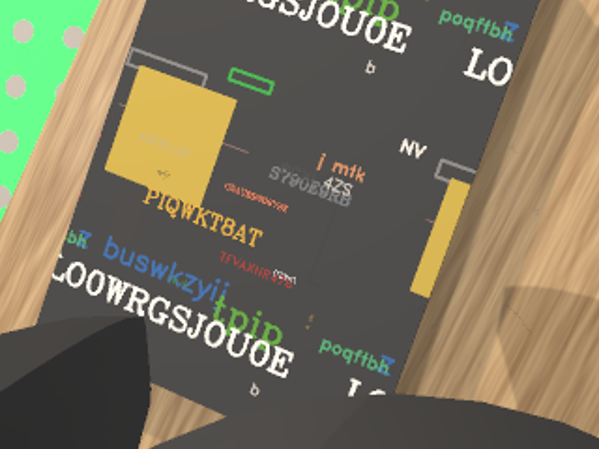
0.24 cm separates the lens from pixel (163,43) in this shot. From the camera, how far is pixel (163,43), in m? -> 0.24 cm can't be right. It looks like about 0.237 metres.
